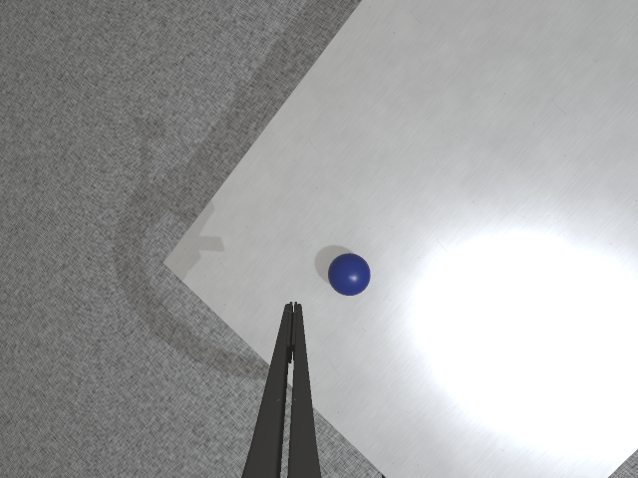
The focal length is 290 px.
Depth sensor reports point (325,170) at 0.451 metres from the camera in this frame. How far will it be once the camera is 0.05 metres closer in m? 0.401 metres
